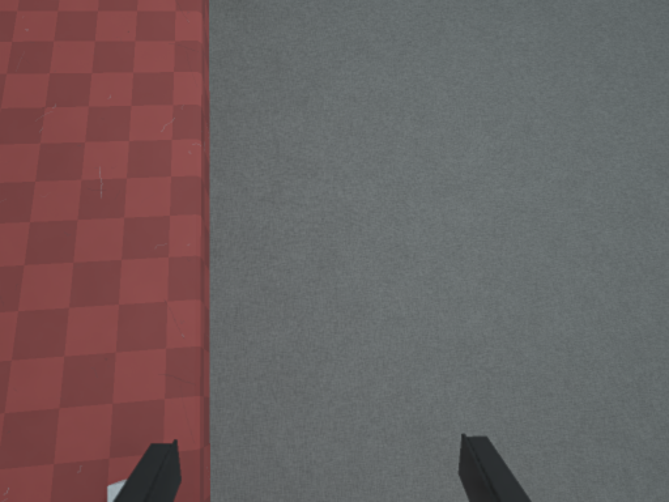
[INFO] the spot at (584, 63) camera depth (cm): 143
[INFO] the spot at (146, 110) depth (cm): 25
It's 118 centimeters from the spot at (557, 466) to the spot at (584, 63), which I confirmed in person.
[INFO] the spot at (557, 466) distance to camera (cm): 104
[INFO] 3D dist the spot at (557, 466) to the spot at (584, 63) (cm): 118
